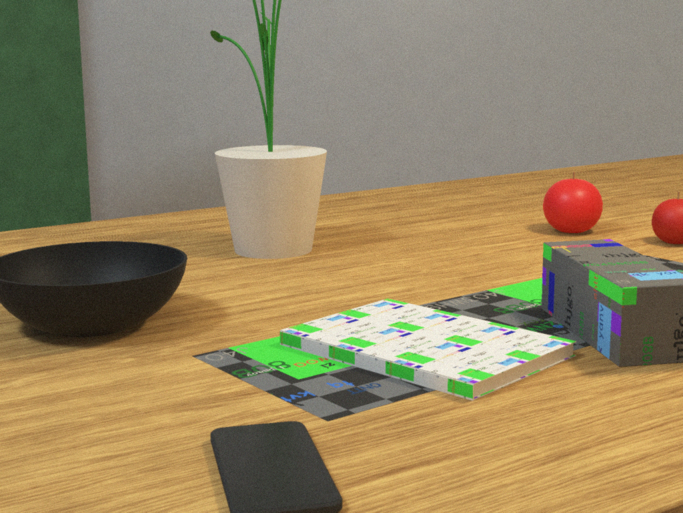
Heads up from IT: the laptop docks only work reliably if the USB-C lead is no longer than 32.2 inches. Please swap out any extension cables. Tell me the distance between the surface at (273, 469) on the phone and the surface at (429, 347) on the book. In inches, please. 10.9
